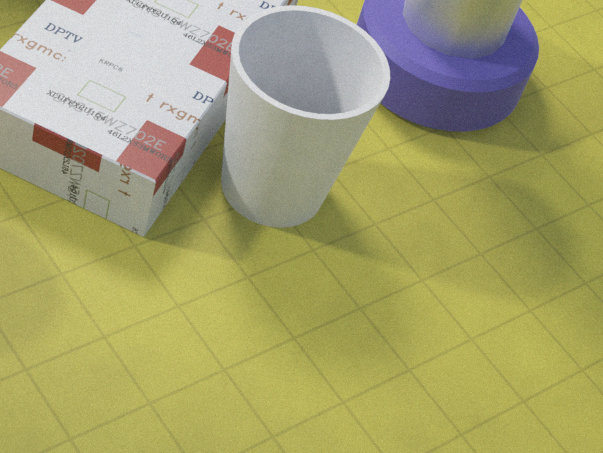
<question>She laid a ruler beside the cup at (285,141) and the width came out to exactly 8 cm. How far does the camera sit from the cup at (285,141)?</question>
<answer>~77.8 cm</answer>
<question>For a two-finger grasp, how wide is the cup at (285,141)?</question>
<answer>8 cm</answer>
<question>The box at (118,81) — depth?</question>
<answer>~82.8 cm</answer>
